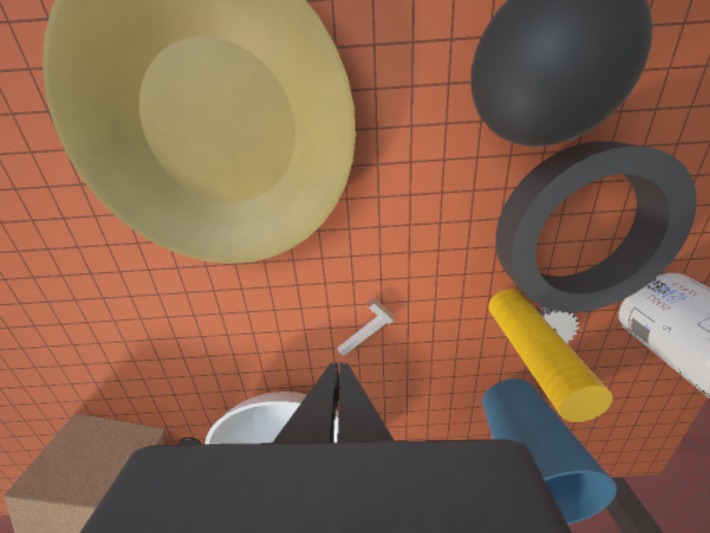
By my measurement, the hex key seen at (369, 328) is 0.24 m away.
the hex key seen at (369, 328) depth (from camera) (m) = 0.24
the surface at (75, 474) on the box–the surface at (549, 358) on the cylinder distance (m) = 0.34
